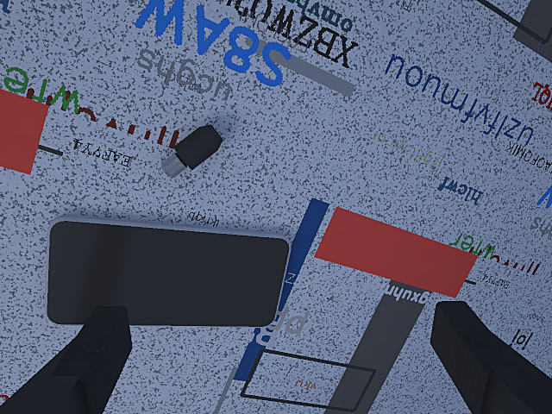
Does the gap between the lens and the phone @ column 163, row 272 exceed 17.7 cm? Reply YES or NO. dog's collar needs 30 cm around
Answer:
YES
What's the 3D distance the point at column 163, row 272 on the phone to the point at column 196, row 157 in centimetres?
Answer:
8.6 cm
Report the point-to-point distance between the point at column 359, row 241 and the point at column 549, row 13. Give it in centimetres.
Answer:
22.1 cm
